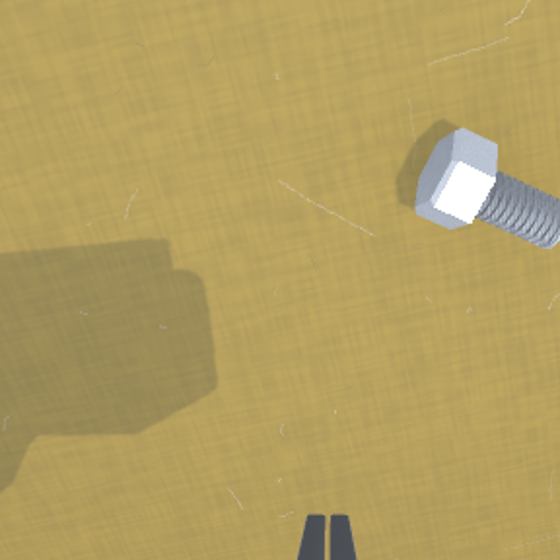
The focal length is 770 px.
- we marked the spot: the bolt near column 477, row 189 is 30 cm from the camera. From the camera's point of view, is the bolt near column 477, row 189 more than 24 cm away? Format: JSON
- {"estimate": true}
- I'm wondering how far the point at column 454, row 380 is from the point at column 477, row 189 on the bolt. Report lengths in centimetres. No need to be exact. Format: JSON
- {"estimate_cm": 11}
